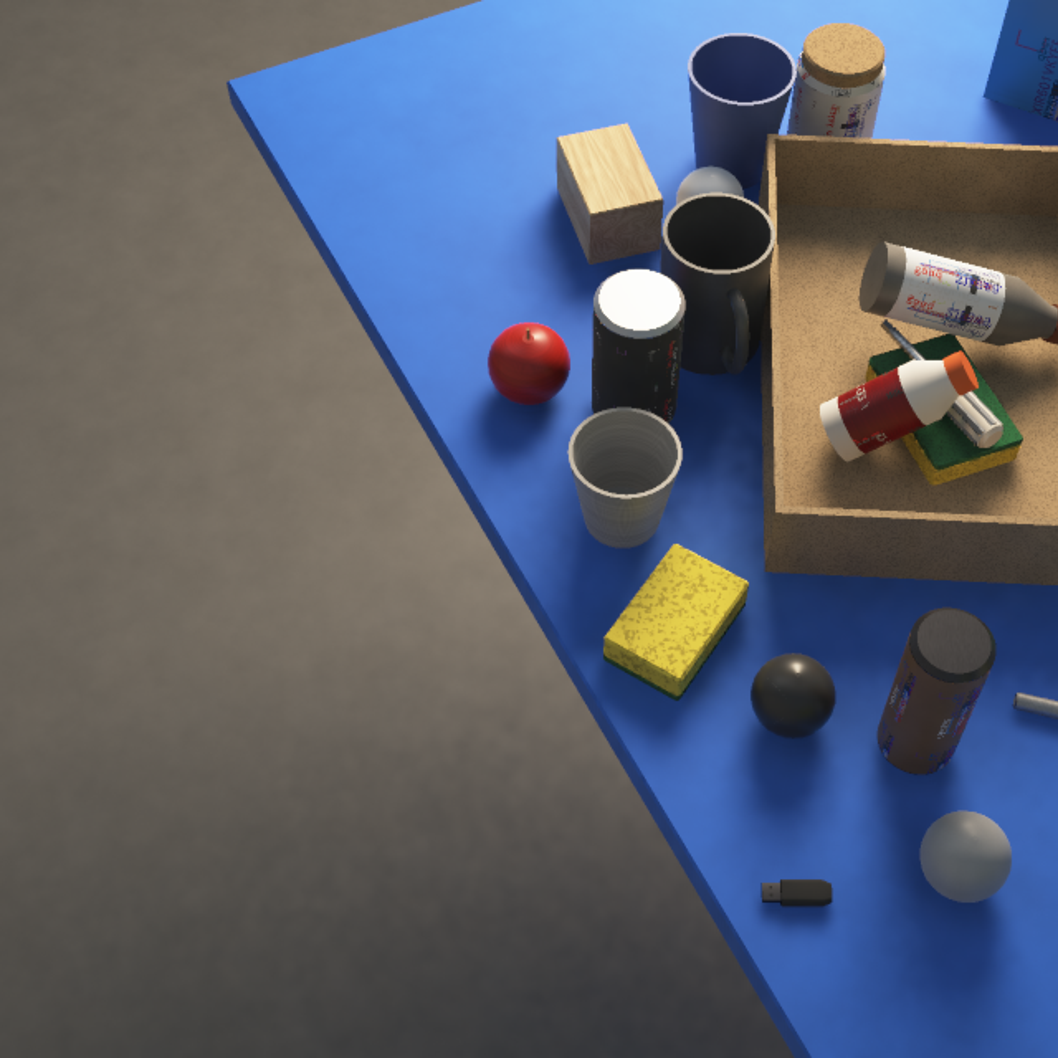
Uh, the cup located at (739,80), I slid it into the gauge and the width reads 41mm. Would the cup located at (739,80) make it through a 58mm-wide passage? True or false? true
